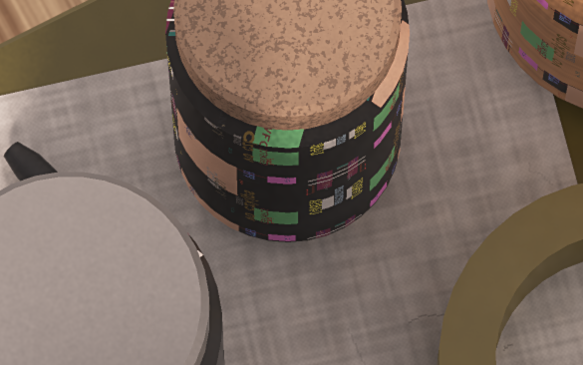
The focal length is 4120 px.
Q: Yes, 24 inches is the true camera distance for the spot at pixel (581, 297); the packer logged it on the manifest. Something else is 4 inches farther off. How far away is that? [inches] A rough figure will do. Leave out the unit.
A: 28
